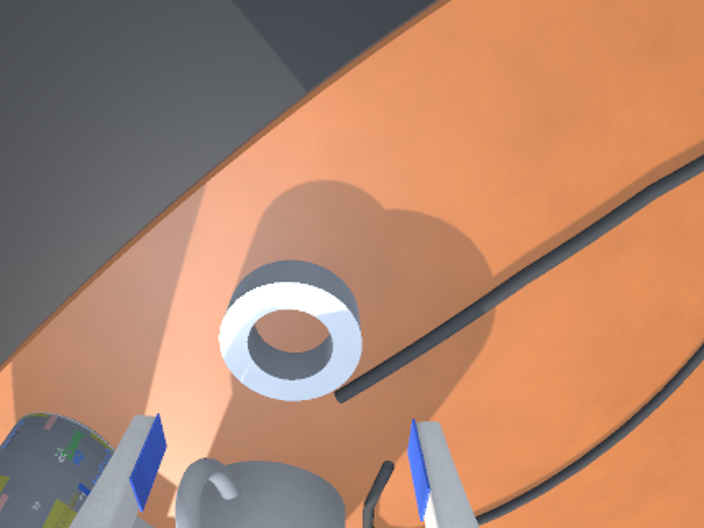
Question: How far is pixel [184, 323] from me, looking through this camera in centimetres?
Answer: 19.4 centimetres

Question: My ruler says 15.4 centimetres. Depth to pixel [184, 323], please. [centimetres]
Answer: 15.4 centimetres

